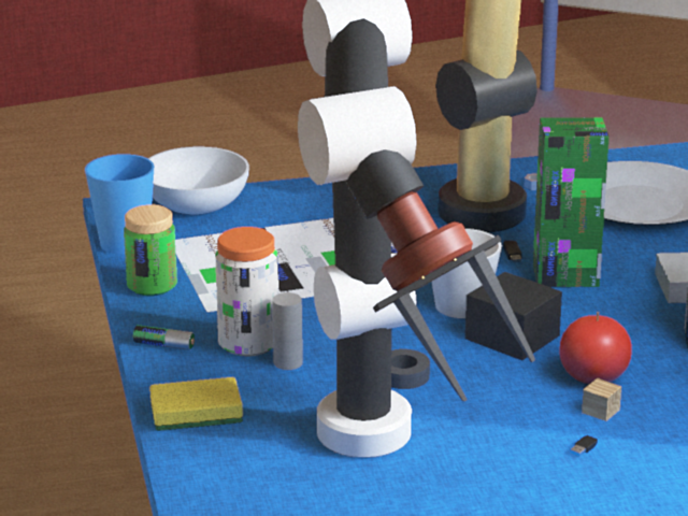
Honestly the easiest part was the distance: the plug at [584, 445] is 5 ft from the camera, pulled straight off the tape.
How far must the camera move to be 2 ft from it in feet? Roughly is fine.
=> 3 ft
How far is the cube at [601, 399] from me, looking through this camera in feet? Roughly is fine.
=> 5 ft
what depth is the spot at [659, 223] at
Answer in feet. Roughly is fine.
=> 6 ft
